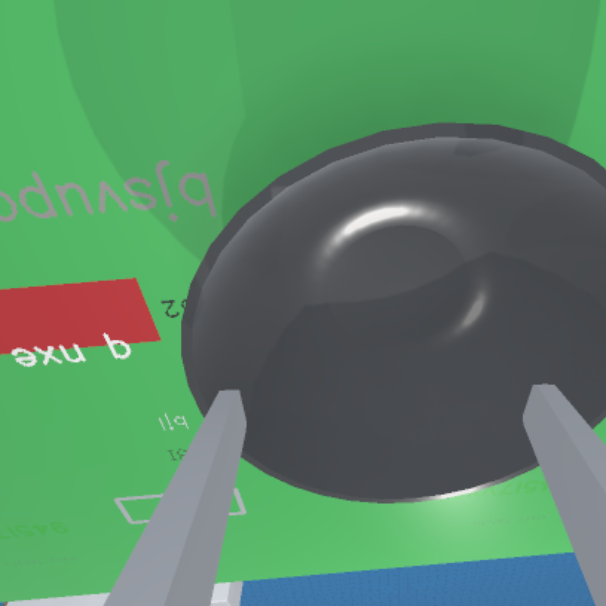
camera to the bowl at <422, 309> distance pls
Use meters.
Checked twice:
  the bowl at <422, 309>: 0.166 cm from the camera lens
Roughly 0.166 meters. The 0.166 cm figure must have the wrong number or unit.

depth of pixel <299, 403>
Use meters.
0.169 meters

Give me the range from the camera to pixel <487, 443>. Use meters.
0.161 meters

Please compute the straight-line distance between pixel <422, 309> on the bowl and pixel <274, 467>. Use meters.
0.084 meters

